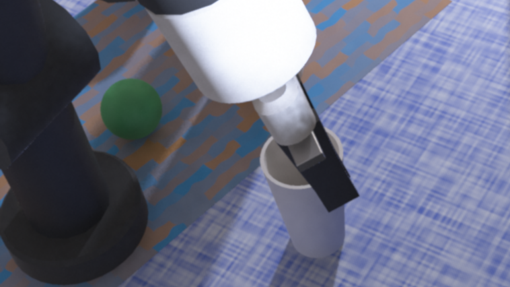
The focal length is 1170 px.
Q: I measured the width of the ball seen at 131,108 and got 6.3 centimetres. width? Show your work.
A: Physical size = 6.3 cm (given)
No estimate is needed, so the answer is 6.3 cm.
